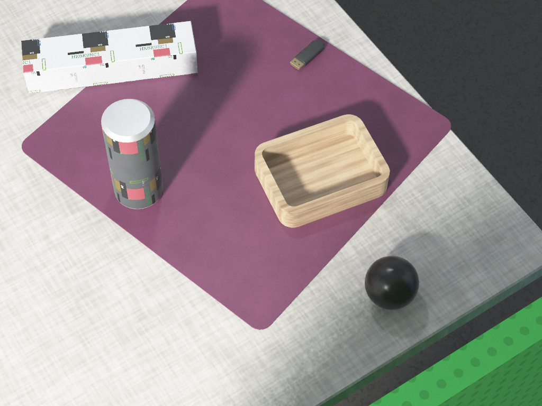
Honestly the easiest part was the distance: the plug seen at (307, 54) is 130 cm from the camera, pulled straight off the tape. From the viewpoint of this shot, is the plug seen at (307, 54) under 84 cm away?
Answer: No.
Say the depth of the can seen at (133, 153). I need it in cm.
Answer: 110.4 cm.
